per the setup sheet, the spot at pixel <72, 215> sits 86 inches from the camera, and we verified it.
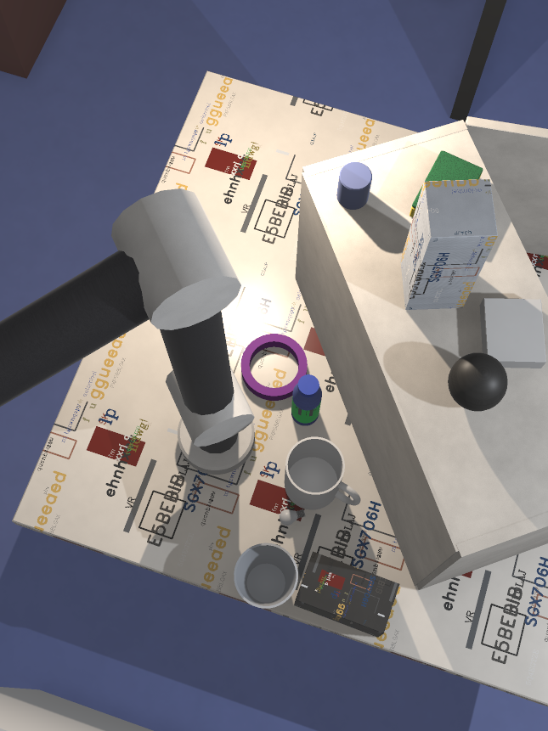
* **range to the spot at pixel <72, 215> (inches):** 86
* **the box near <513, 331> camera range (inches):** 42.4
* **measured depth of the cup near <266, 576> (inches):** 51.4
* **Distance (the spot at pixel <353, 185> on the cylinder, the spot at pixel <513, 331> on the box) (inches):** 9.8
